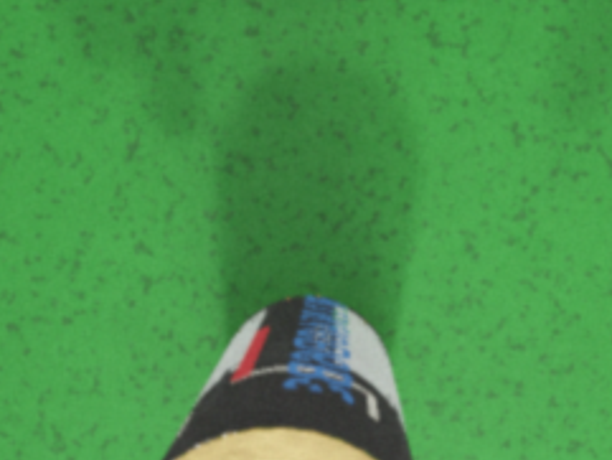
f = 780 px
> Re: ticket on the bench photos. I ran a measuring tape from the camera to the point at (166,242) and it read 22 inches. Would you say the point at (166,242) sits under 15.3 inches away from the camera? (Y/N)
N
